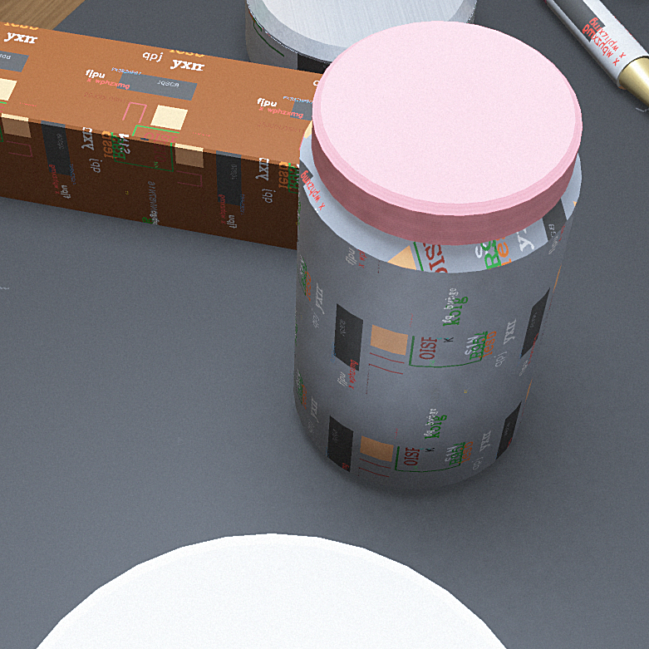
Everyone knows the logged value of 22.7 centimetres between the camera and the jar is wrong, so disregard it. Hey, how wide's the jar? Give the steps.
Distance ≈ 38.6 cm
Endpoints: (298, 222), (555, 286)
Apparent span = √((555 - 298)² + (286 - 222)²) = 265 px
Focal length ≈ 1480 px
Real span = distance · apparent span / focal length = 38.6 · 265 / 1480 = 6.9 cm
